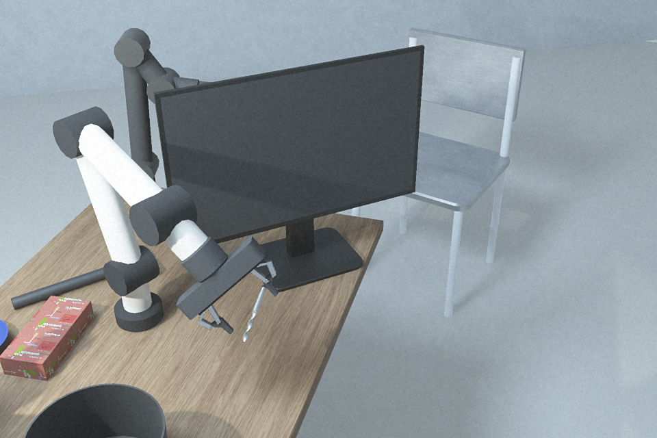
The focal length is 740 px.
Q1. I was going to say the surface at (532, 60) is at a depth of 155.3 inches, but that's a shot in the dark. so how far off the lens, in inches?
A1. 185.4 inches

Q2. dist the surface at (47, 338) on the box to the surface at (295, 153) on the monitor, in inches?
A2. 22.6 inches

